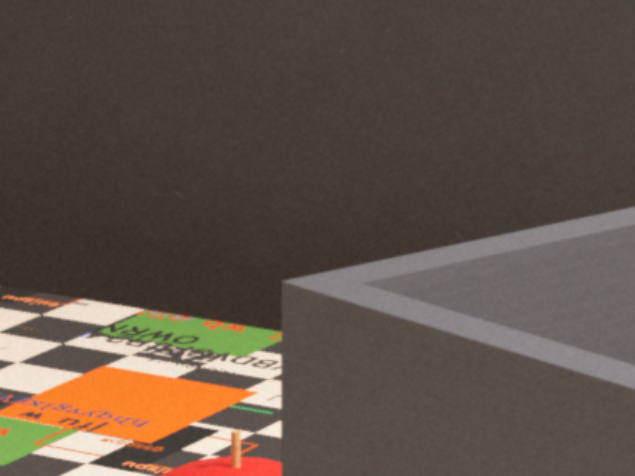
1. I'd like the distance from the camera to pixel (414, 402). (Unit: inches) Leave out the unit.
33.5
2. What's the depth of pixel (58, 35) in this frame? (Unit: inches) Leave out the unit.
62.8
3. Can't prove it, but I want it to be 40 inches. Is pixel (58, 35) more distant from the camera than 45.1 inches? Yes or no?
Yes
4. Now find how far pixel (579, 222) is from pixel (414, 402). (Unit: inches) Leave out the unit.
4
